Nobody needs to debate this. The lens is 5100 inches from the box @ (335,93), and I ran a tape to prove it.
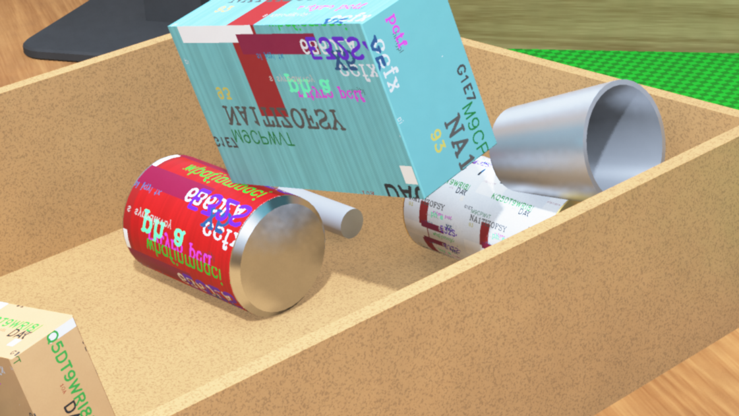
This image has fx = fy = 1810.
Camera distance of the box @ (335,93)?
Roughly 37.6 inches. The 5100 inches figure must have the wrong number or unit.
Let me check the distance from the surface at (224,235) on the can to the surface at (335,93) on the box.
About 5.2 inches apart.
